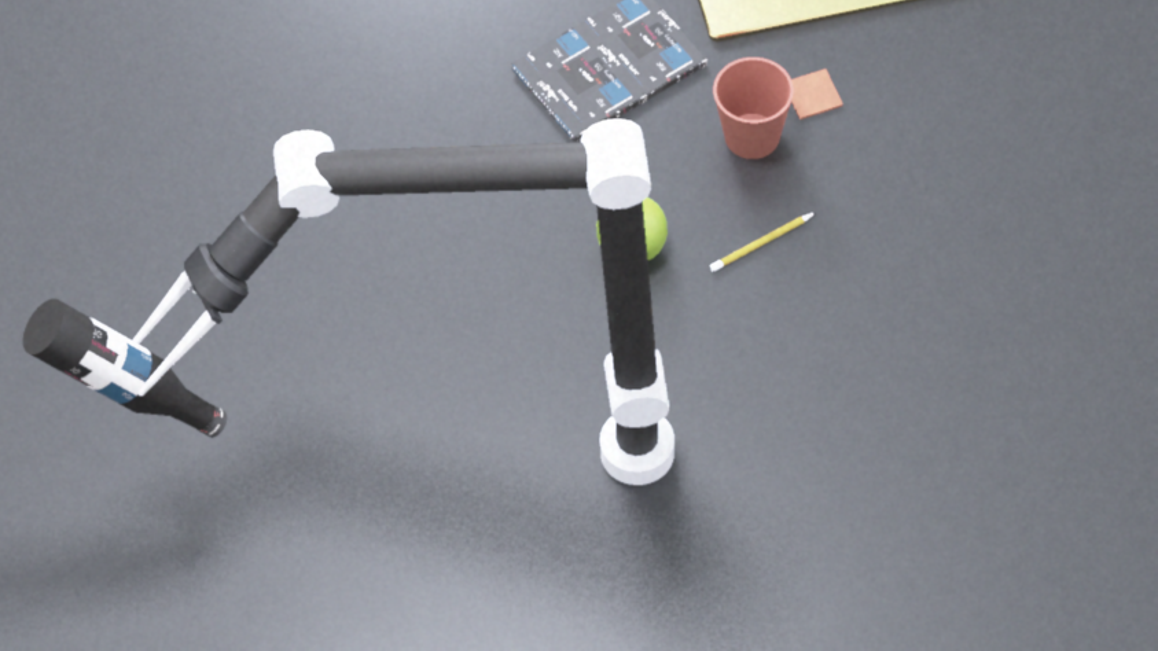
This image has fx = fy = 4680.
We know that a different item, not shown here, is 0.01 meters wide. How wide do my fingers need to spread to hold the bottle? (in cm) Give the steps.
Depth: about 458.0 cm
Endpoints: (112, 399), (141, 347)
Apparent span = sqrt((141 - 112)^2 + (399 - 347)^2) = 60 px
Physical span = depth * apparent span / focal length = 458.0 * 60 / 4680 = 5.9 cm
